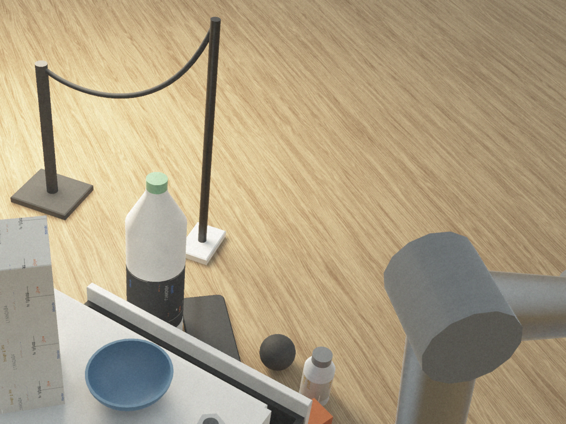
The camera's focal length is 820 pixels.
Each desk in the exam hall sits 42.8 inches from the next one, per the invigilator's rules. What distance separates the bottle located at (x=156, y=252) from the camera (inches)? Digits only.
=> 45.7
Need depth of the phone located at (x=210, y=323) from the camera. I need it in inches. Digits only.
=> 52.8
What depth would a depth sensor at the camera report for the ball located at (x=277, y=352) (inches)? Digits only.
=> 49.5
